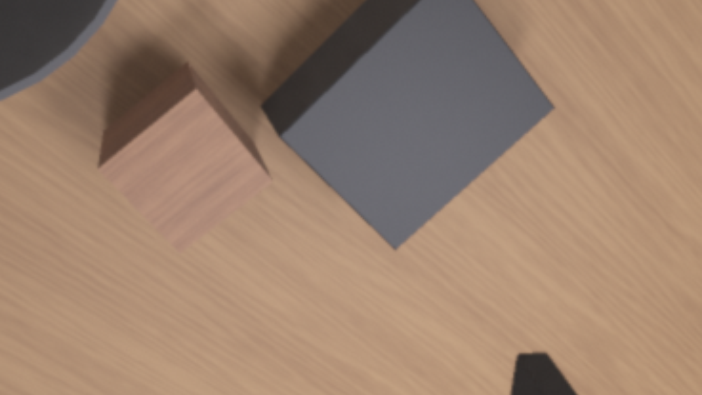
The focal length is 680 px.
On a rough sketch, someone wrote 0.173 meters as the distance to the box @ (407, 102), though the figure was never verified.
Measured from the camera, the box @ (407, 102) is 0.278 meters away.
